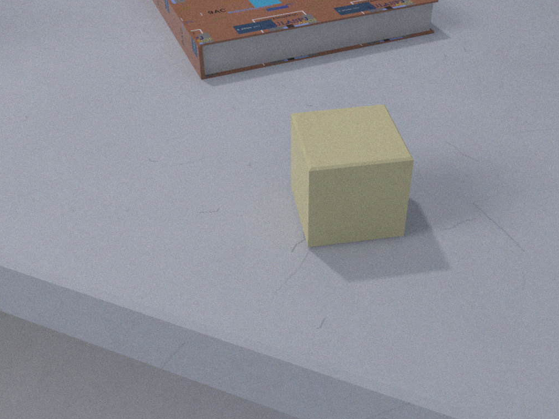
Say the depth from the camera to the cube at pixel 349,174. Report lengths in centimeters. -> 21.6 cm
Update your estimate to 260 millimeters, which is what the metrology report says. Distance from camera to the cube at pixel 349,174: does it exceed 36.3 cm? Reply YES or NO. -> NO
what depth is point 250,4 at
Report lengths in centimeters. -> 41.3 cm
